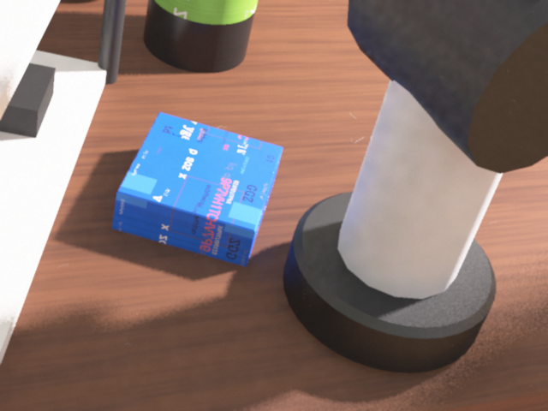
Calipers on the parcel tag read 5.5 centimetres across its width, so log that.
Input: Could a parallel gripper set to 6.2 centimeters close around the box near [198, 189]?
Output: no
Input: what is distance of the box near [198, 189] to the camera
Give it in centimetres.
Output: 55.4
